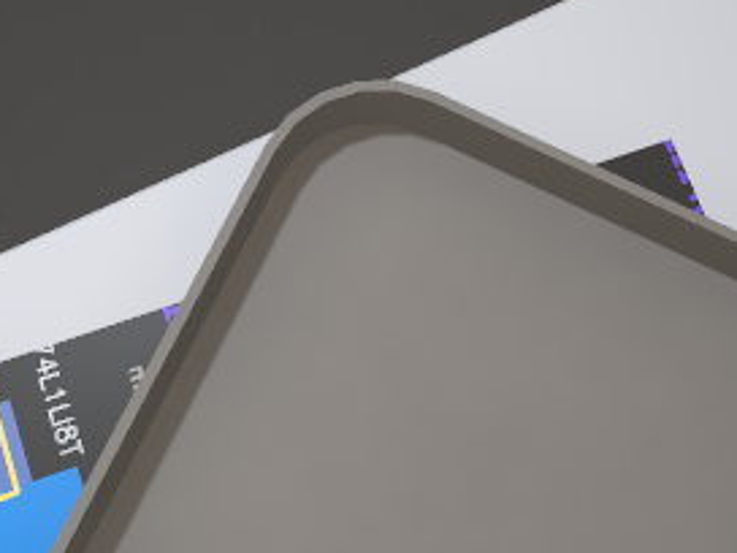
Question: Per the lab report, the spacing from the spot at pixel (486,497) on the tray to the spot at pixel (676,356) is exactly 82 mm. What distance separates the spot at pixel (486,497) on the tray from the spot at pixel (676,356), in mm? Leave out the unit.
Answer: 82

